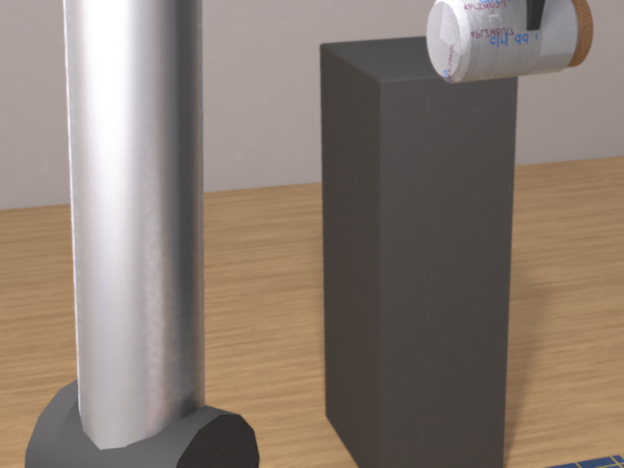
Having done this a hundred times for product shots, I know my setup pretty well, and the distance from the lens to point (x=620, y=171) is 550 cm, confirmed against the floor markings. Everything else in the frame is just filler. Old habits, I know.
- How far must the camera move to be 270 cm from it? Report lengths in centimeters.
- 280 cm.
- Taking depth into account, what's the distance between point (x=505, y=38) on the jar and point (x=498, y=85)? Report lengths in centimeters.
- 130.6 cm.
